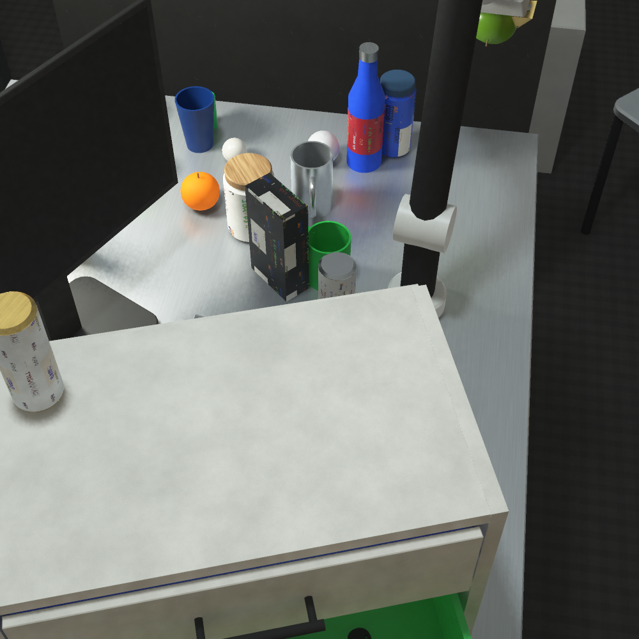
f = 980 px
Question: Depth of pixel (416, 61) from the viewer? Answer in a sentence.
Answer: Pixel (416, 61) is at a depth of 198.4 cm.

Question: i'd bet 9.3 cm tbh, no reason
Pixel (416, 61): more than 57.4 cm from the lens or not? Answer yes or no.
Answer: Yes

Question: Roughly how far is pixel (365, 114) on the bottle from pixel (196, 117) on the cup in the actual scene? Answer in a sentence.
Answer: The Euclidean distance from pixel (365, 114) on the bottle to pixel (196, 117) on the cup measures 28.7 cm.

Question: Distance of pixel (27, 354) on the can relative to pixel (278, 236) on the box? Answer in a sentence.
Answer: The distance from pixel (278, 236) on the box to pixel (27, 354) on the can is 53.8 cm.

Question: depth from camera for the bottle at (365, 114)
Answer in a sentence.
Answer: The camera is separated from the bottle at (365, 114) by 158 cm.

